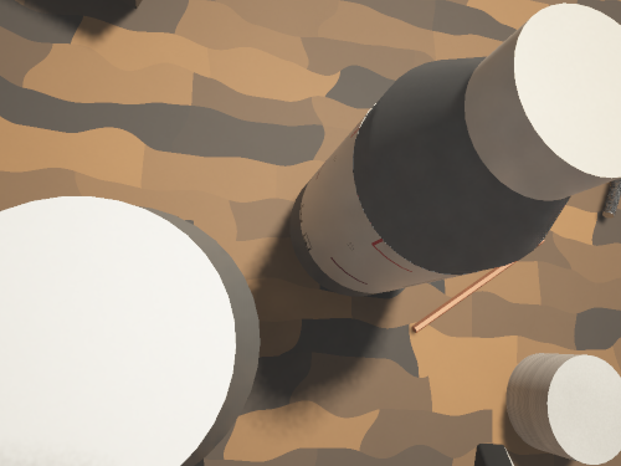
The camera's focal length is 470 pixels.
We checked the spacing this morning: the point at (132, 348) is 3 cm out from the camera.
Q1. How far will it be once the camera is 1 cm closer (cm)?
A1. 2 cm

